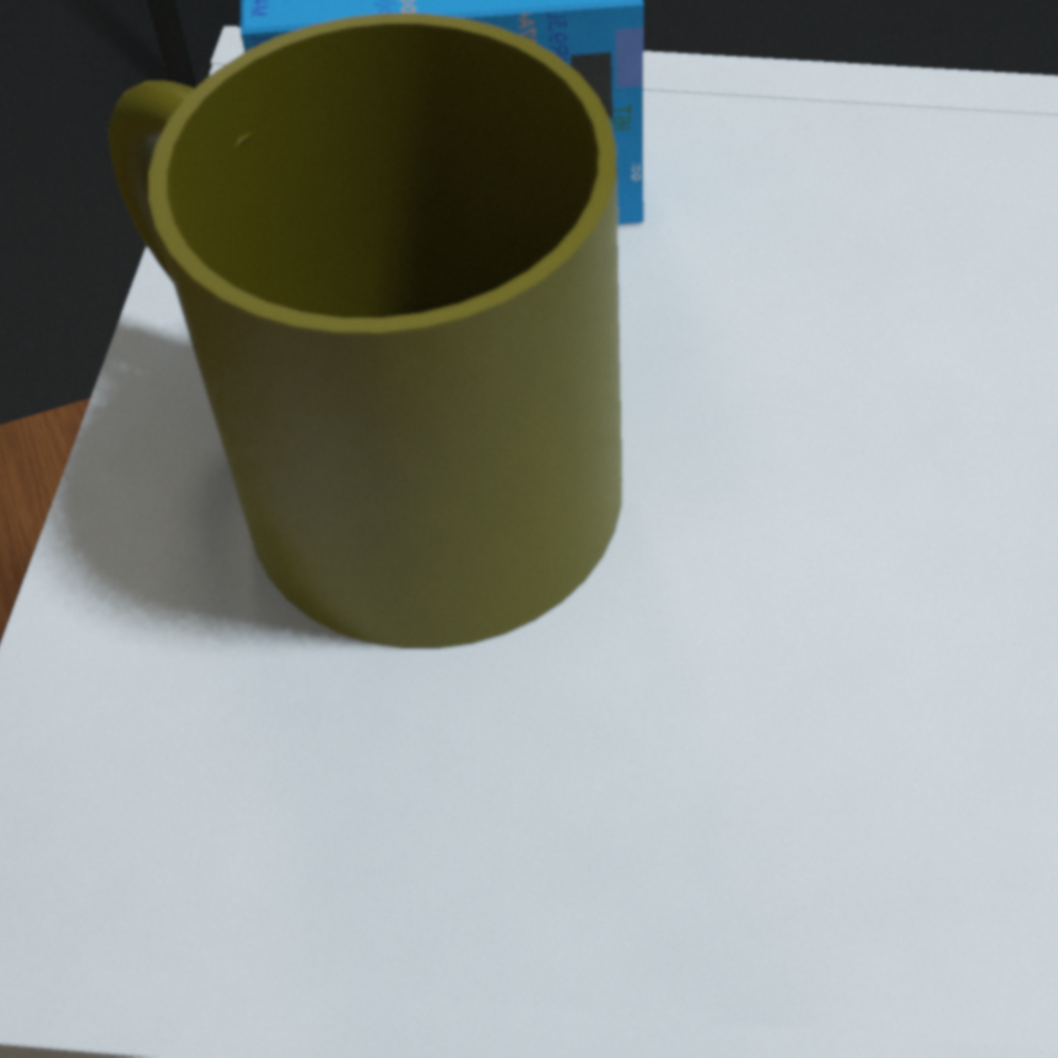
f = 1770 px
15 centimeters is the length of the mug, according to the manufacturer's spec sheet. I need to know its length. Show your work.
Real size ≈ 15.0 cm (as stated)
No estimate is needed, so the answer is 15.0 cm.
